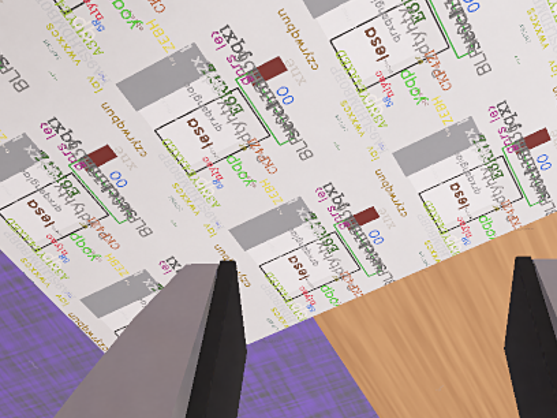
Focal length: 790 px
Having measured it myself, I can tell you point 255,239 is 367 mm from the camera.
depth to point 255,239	367 mm
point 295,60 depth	316 mm
